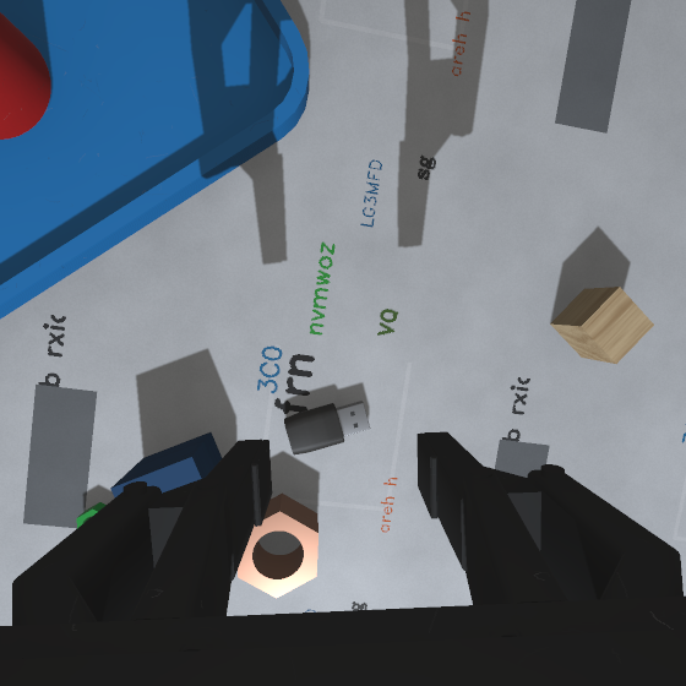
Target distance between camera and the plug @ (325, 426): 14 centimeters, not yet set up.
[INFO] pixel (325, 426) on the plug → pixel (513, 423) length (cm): 9
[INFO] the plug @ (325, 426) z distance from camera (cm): 18
